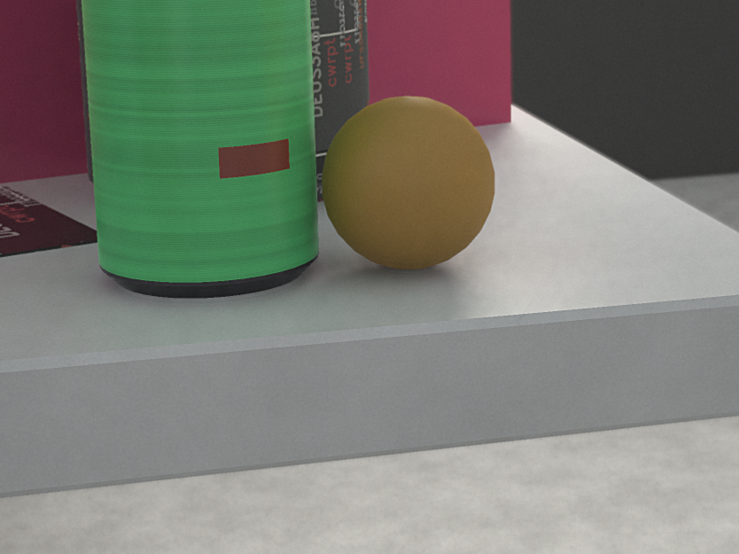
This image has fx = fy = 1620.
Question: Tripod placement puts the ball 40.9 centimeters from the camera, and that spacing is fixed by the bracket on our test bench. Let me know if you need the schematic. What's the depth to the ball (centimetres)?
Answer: 40.9

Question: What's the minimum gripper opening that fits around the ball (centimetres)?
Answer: 4.5

